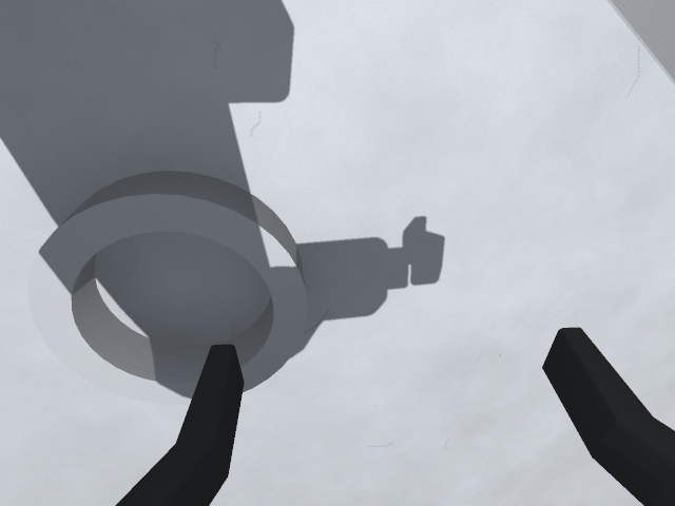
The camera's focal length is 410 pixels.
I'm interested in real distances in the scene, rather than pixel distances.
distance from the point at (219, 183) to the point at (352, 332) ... 4.1 inches
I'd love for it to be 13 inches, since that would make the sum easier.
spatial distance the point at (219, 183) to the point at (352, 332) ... 4.1 inches
